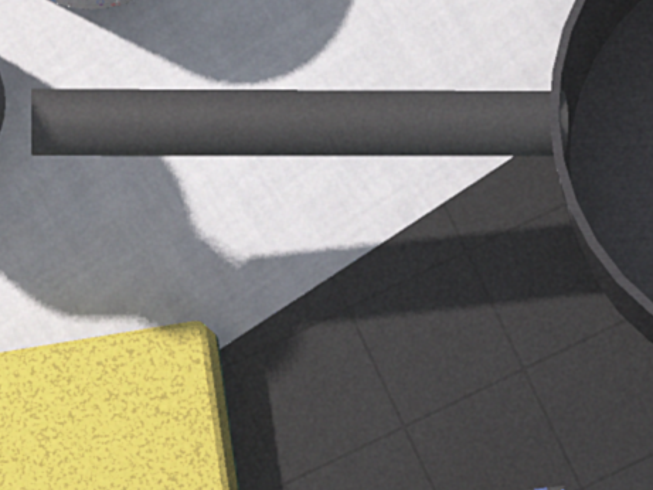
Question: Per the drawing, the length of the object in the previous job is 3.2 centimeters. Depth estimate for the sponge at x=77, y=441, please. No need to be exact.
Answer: 94 centimeters

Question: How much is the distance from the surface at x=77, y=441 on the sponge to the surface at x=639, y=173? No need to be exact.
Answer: 22 centimeters

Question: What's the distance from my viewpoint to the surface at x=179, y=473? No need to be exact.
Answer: 93 centimeters

